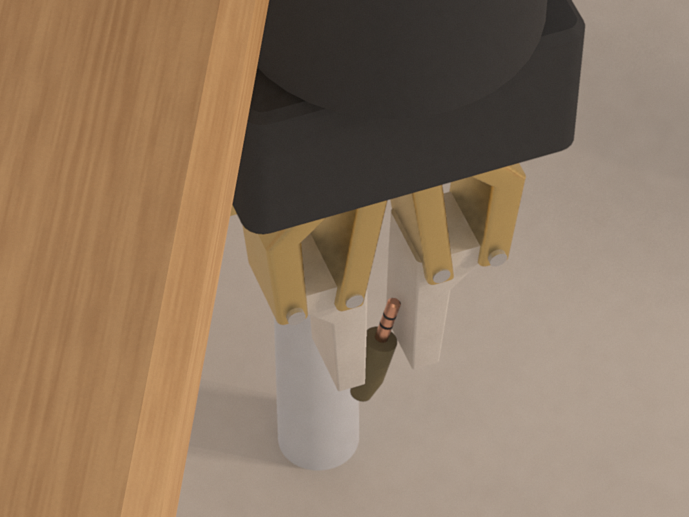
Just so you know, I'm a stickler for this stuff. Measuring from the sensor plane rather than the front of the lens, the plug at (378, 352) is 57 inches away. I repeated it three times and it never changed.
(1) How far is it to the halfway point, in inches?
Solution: 28.5 inches.
